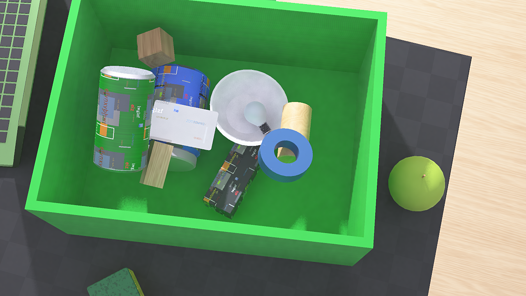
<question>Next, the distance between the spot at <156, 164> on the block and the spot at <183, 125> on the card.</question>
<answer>~2.6 inches</answer>
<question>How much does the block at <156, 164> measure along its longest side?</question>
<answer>~2.2 inches</answer>
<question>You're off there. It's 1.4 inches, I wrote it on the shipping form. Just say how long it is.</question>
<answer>1.4 inches</answer>
